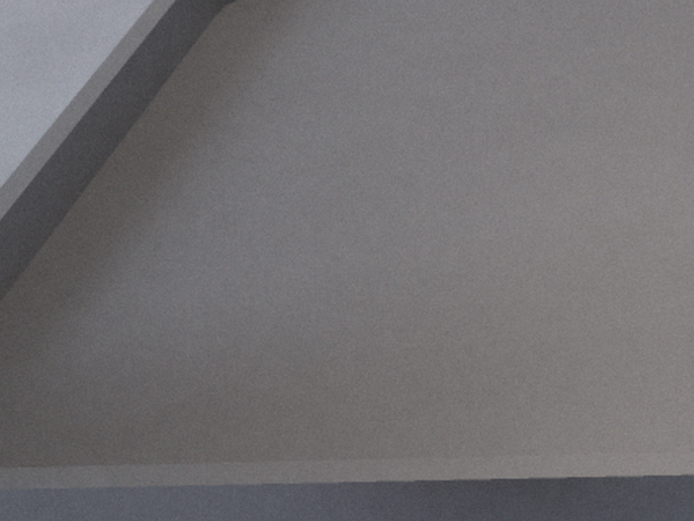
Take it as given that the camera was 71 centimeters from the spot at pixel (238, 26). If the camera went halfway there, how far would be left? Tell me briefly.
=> Going by the figure you gave, it's 35.5 centimeters.
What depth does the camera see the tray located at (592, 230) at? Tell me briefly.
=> Seen from the camera, the tray located at (592, 230) lies at a depth of 55.6 centimeters.
